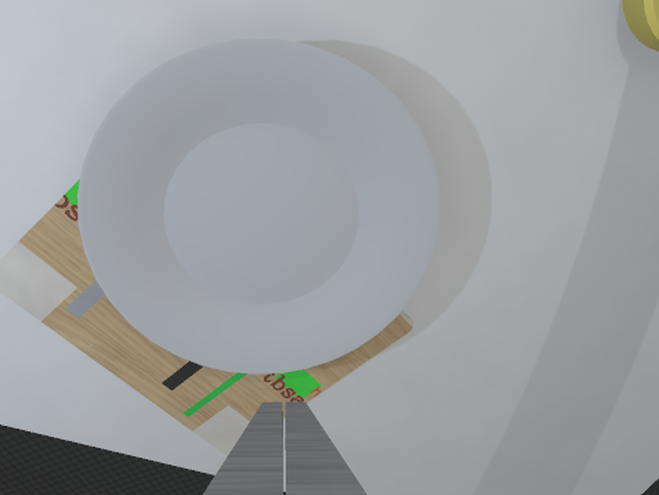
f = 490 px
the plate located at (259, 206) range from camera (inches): 12.9
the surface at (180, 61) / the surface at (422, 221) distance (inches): 7
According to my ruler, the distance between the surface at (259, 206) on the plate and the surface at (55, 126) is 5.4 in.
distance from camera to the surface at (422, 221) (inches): 13
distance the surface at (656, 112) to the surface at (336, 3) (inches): 8.8
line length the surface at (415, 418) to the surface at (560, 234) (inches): 7.7
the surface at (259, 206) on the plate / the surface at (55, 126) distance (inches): 5.4
